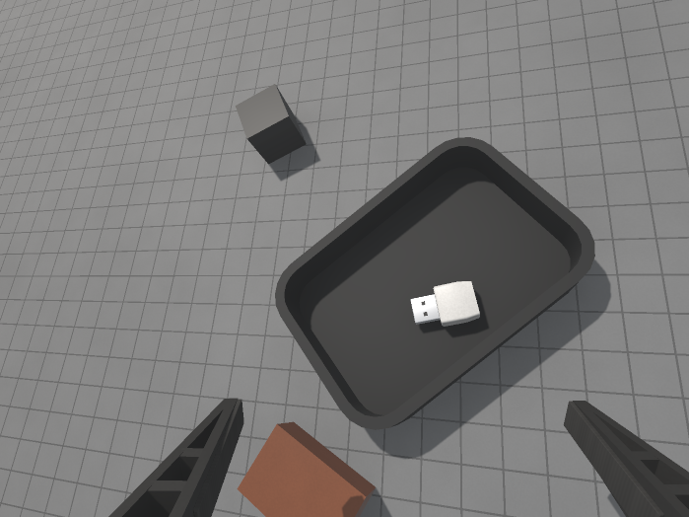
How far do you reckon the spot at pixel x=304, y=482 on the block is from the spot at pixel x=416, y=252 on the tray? Around 121 millimeters.
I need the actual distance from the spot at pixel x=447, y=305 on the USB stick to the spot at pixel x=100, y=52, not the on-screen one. Around 374 millimeters.
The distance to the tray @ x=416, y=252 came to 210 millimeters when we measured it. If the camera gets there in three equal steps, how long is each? 70 millimeters.
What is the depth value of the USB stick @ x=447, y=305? Around 186 millimeters.
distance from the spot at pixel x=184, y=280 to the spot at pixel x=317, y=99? Around 146 millimeters.
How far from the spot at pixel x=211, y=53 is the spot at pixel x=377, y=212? Around 208 millimeters.
